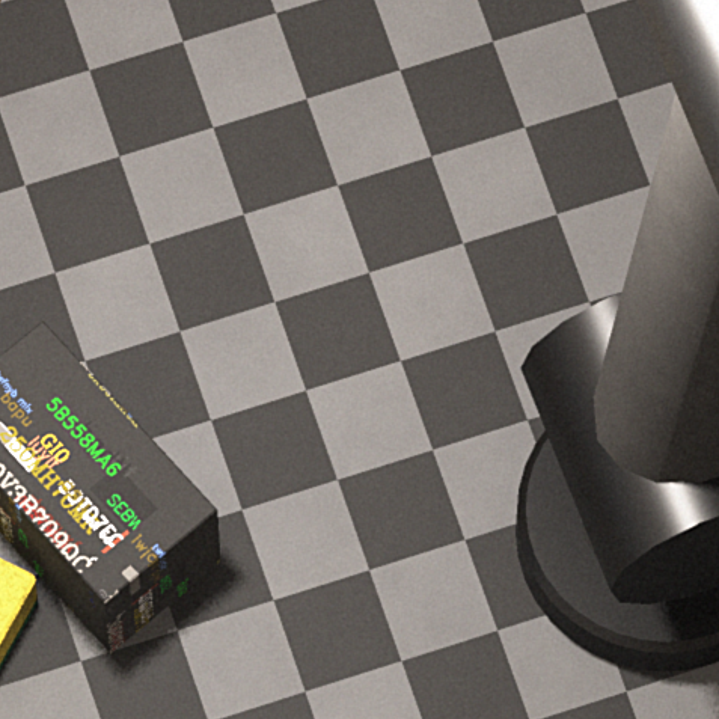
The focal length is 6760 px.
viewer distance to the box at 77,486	9.9 feet
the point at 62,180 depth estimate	10.3 feet
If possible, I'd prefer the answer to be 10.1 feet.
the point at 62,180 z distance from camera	10.3 feet
